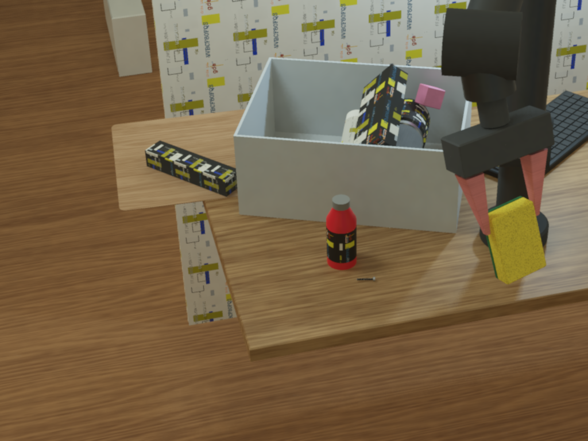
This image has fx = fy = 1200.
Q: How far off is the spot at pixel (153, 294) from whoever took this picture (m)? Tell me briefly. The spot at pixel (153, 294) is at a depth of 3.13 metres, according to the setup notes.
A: Based on your figure, 3.13 metres.
